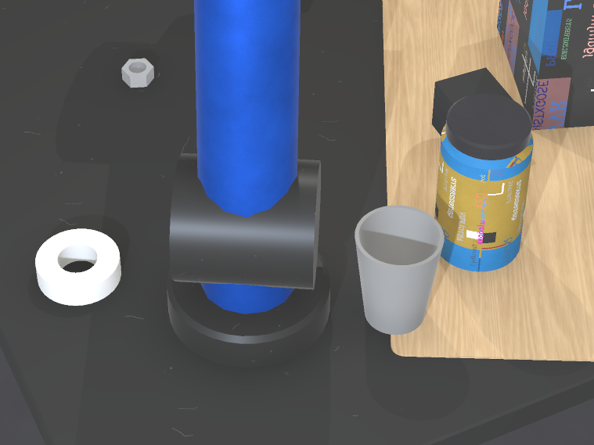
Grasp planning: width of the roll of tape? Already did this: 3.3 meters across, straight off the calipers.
It looks closer to 0.07 meters, so I'd double-check that 3.3 meters.
